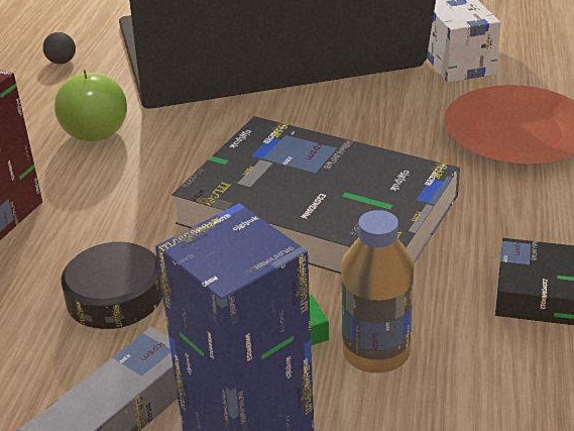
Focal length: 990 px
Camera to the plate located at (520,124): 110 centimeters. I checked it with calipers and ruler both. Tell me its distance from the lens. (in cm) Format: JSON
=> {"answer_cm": 110}
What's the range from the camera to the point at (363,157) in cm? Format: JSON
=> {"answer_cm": 100.1}
